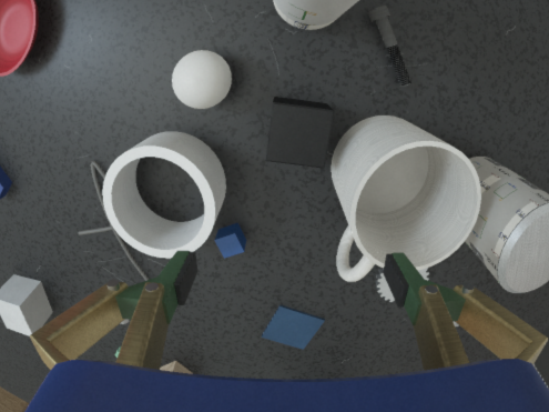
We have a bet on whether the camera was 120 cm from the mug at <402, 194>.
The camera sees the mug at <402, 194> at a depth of 27 cm.
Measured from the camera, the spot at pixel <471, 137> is 25 cm away.
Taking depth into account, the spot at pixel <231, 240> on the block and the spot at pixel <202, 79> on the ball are 14 cm apart.
